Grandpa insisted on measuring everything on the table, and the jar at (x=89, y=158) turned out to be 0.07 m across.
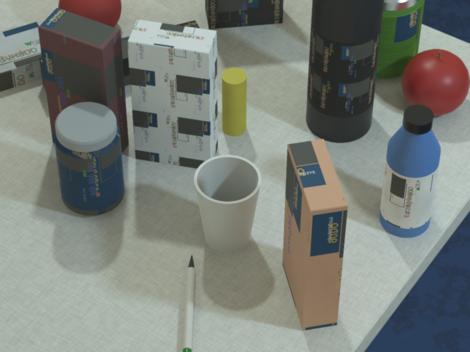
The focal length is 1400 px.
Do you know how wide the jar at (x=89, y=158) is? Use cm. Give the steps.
Actual size ~ 7.0 cm (given)
So the width is 7.0 cm.
